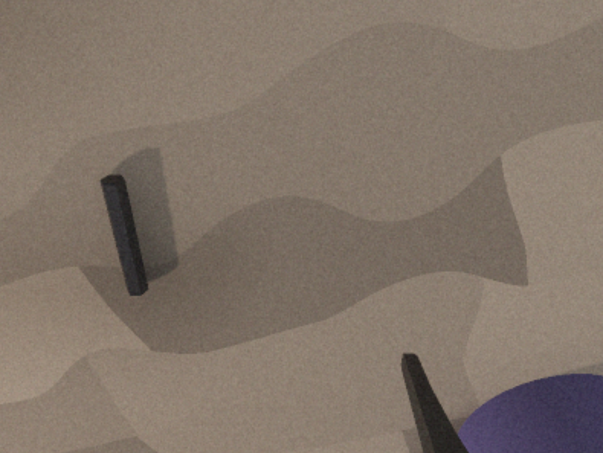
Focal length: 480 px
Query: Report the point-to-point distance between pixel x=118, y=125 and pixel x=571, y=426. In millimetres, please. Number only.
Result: 234
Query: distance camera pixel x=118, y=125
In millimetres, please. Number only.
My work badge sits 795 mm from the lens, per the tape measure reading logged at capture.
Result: 165
